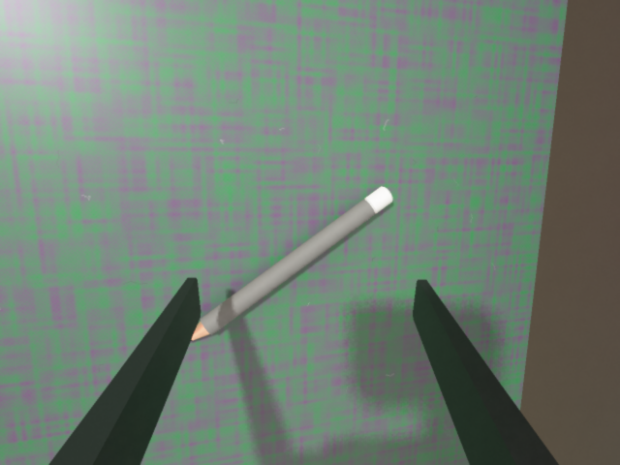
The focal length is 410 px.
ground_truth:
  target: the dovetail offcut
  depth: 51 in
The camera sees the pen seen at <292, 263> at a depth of 7.5 in.
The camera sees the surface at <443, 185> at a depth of 8.5 in.
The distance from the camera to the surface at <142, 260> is 7.1 in.
